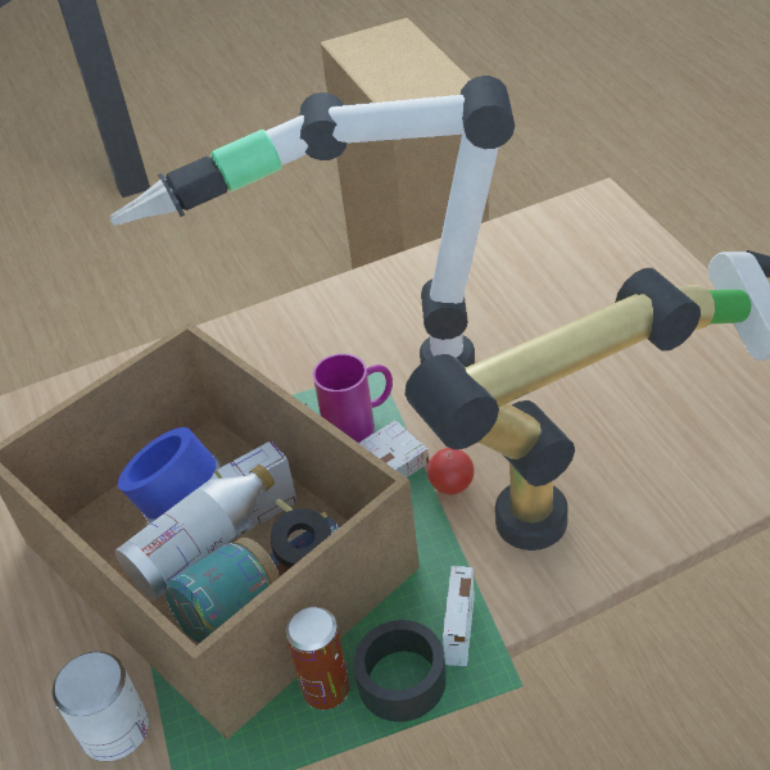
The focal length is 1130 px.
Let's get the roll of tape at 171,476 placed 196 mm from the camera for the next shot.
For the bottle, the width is 65 mm.
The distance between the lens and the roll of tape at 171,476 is 1284 mm.
